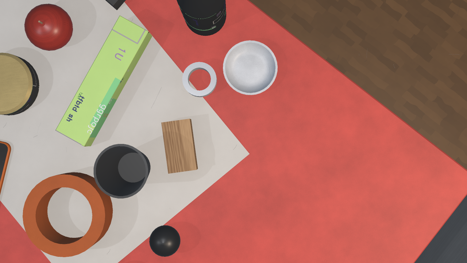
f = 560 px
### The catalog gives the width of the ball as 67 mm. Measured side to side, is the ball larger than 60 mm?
yep

